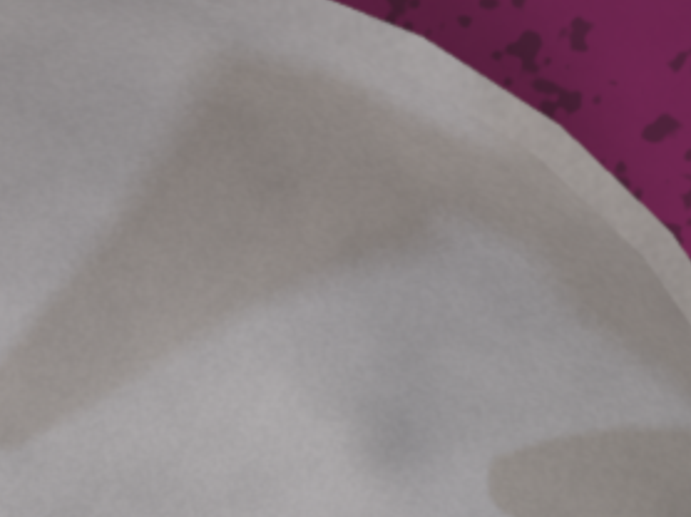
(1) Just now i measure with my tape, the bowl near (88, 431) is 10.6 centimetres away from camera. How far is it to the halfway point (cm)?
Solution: Going by the figure you gave, it's 5.3 centimetres.
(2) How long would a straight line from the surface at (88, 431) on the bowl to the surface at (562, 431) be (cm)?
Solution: Straight line: 5.3 centimetres.
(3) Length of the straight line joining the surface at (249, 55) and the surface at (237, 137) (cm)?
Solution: 1.3 centimetres
